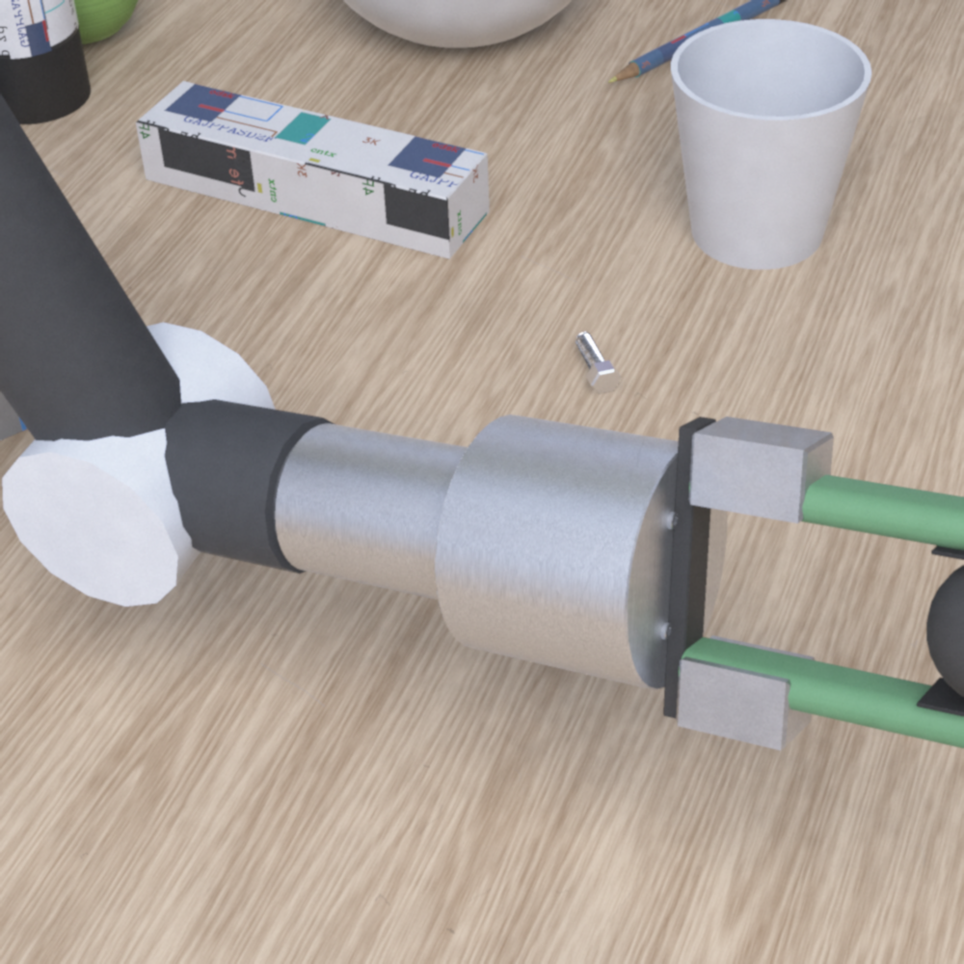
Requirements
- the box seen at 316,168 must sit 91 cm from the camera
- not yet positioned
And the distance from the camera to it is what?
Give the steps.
True span ~ 18.4 cm
Endpoints: (136, 123), (489, 211)
Span in the image = sqrt((489 - 136)**2 + (211 - 123)**2) = 364 px
Focal length ~ 1840 px
Depth = focal length * true span / span in the image = 1840 * 18.4 / 364 = 93.0 cm
